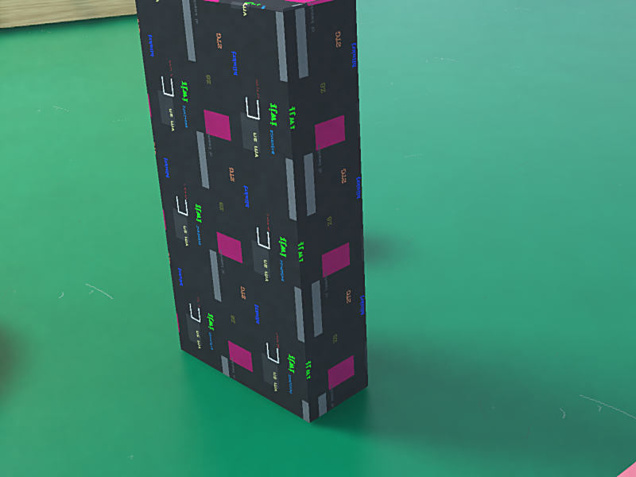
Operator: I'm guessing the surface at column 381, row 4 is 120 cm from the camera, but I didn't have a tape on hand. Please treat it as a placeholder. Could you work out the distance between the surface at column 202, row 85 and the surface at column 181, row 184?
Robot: About 5.1 cm
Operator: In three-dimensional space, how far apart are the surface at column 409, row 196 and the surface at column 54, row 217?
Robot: About 23.1 cm
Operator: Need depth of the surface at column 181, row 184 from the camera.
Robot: About 38.3 cm
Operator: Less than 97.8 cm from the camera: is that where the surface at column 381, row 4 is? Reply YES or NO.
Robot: NO
